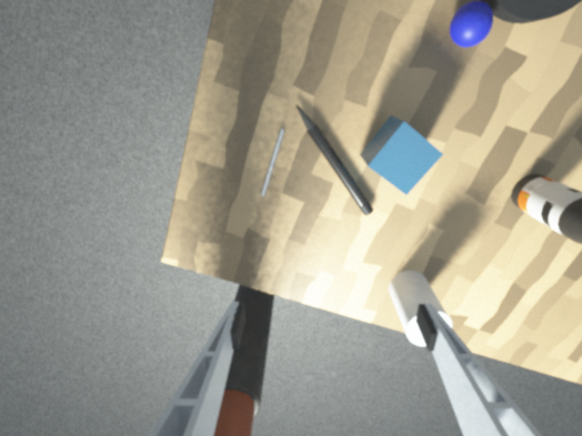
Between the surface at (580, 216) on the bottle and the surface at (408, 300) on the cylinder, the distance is 7.3 in.
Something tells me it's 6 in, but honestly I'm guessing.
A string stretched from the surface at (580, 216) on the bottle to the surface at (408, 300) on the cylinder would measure 7.3 in.
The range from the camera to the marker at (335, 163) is 14.4 in.
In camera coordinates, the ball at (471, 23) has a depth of 11.5 in.
